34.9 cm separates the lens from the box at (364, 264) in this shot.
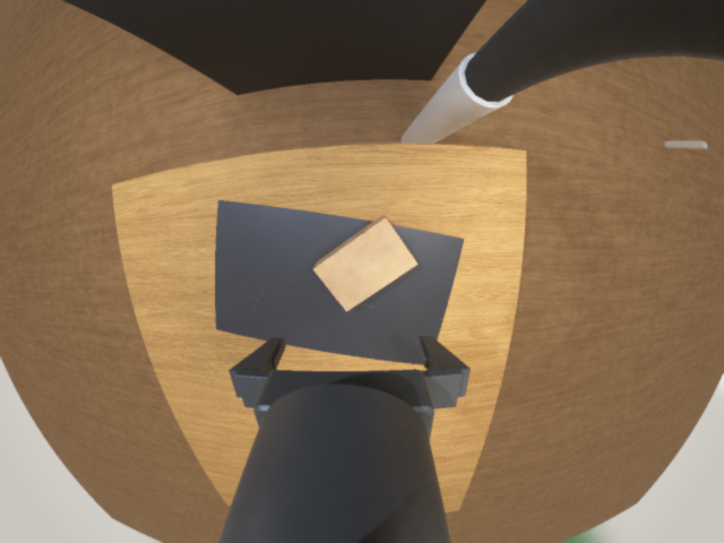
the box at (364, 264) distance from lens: 34.9 cm
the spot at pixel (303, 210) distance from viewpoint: 37 cm
